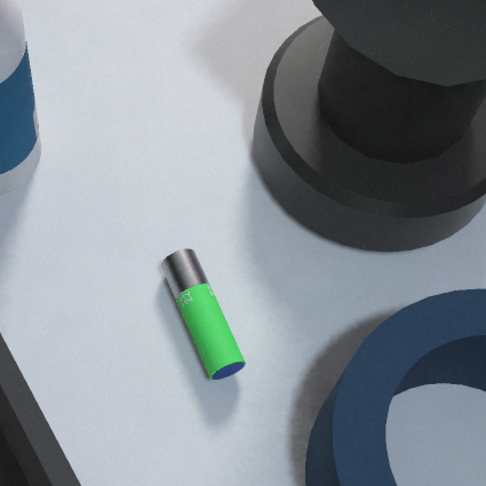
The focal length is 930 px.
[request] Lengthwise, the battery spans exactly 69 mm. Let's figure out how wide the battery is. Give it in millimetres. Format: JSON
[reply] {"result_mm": 18}
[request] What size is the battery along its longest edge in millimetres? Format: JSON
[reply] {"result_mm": 69}
